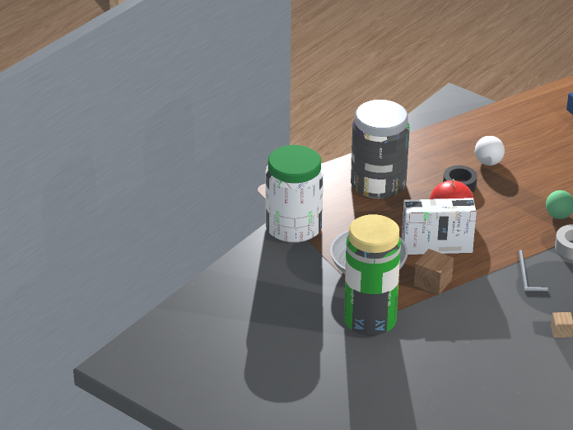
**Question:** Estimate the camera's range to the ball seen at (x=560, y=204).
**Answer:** approx. 7.6 ft

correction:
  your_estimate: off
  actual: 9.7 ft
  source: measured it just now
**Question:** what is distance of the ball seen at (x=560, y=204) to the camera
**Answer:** 9.7 ft

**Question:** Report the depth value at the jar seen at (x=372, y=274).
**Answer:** approx. 8.7 ft

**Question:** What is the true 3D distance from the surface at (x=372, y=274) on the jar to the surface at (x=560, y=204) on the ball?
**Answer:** approx. 1.5 ft

